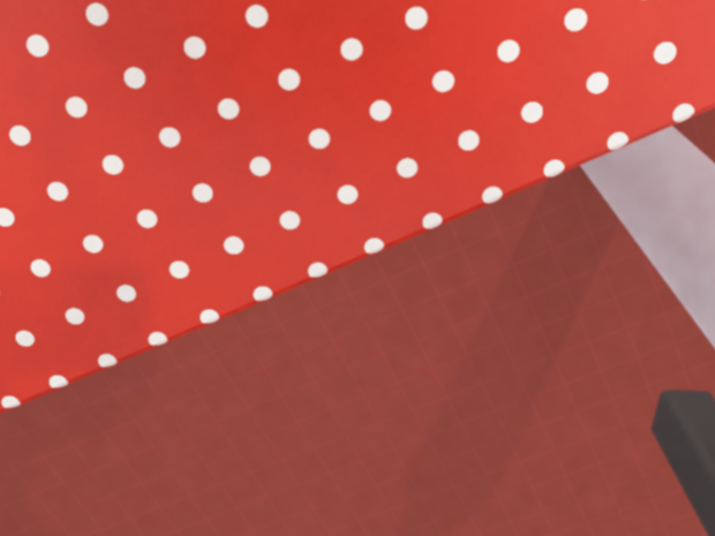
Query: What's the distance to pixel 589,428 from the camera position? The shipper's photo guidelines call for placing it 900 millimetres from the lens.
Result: The z-distance from the camera to pixel 589,428 is 1100 millimetres.
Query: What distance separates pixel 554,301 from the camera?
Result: The distance between the lens and pixel 554,301 is 1014 millimetres.
